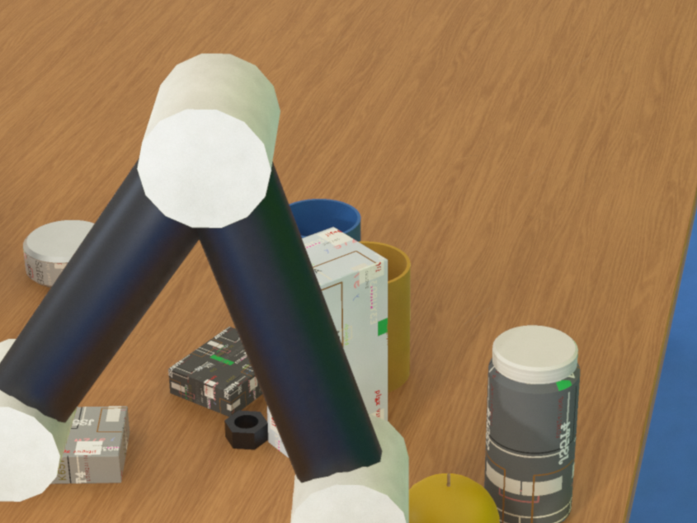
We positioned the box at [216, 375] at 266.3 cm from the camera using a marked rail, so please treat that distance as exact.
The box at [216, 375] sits 266.3 cm from the camera.
